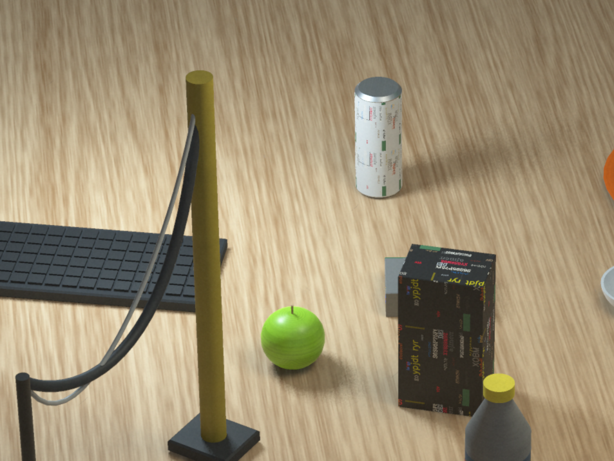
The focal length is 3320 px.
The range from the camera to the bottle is 3.15 m.
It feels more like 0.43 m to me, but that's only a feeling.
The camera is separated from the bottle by 3.15 m.
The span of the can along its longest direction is 0.14 m.
